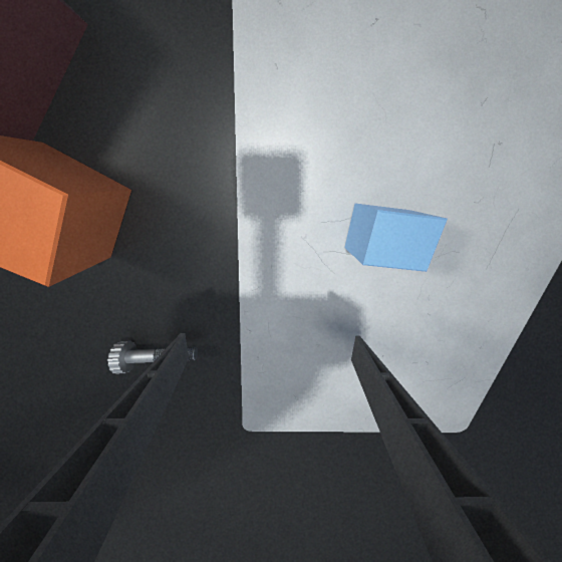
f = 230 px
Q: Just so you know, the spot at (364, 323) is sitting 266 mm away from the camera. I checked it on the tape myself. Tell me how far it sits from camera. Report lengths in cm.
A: 26.6 cm
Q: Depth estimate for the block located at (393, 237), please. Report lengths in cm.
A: 17.1 cm
